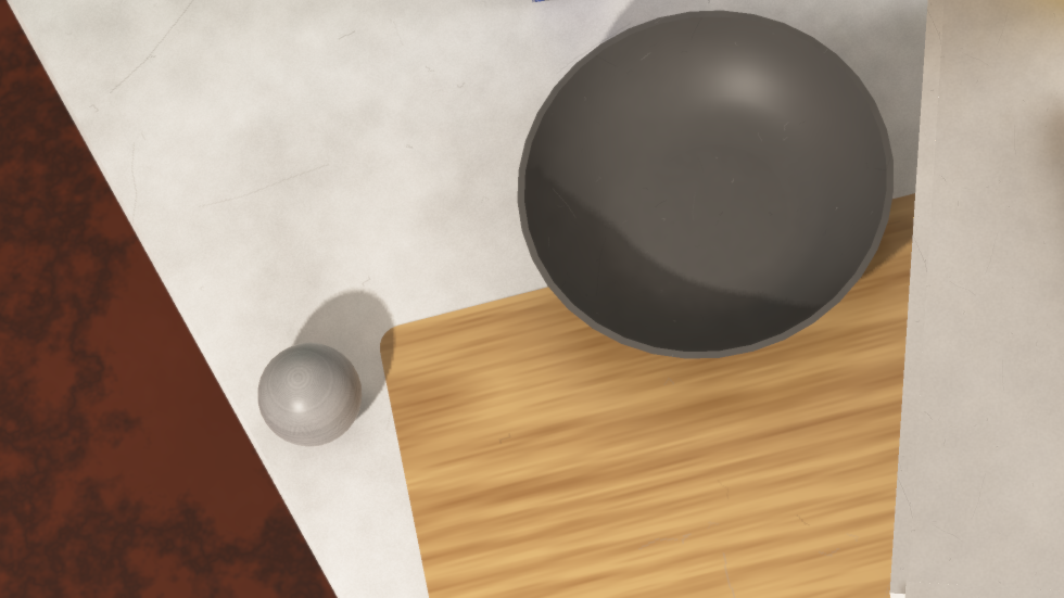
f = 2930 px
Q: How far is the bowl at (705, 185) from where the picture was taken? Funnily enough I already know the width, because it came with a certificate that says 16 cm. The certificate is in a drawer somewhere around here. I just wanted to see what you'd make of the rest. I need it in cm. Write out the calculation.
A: Actual span = 16.0 cm (from the question)
Opposite edges: (518, 185), (893, 185)
Span in pixels = 893 − 518 = 375 px
Distance = focal length × actual span / span in pixels = 2930 × 16.0 / 375 = 125.0 cm
